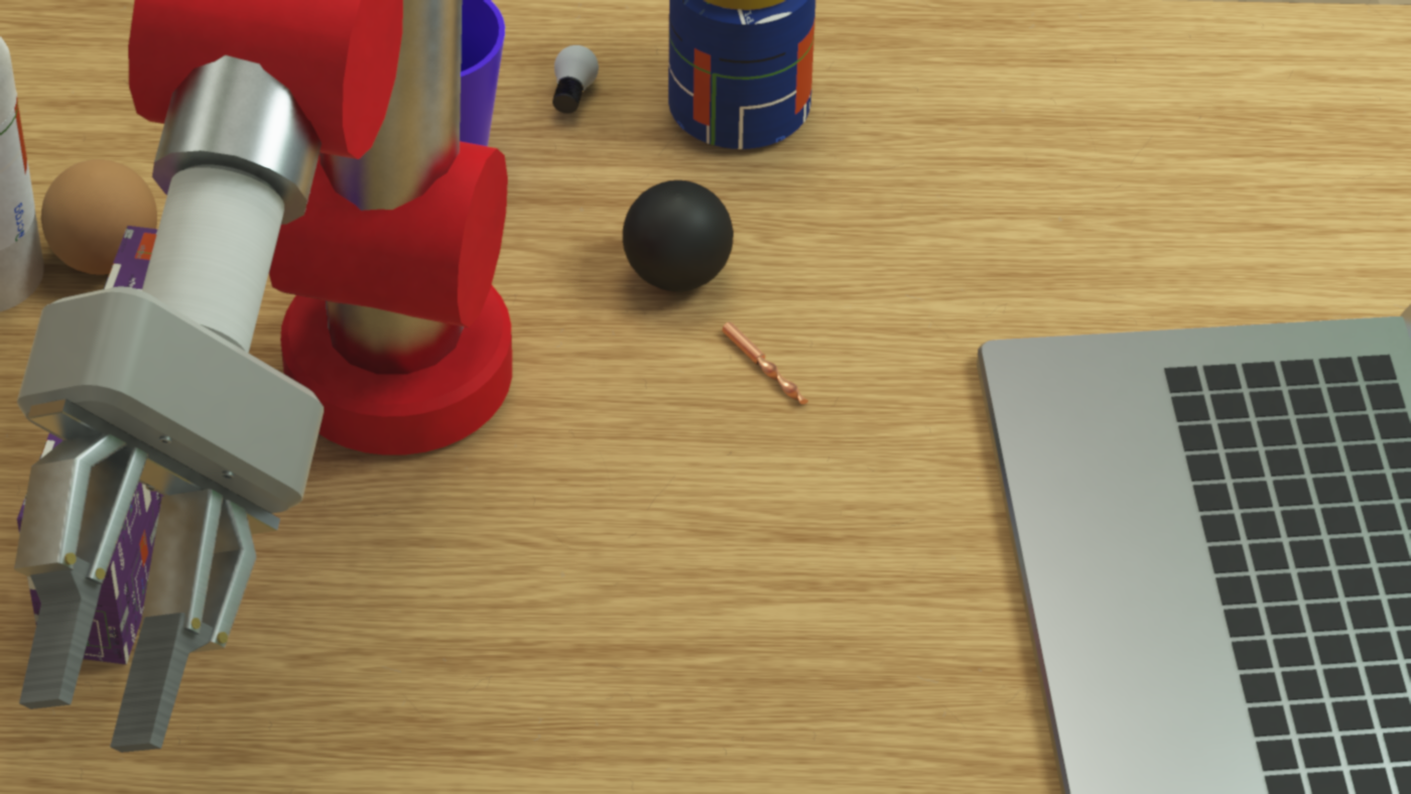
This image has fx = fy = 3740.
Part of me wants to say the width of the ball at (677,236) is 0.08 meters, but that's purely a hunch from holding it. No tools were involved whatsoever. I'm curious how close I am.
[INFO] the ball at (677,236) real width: 0.05 meters.
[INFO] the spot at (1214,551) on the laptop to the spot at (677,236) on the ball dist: 0.3 meters.
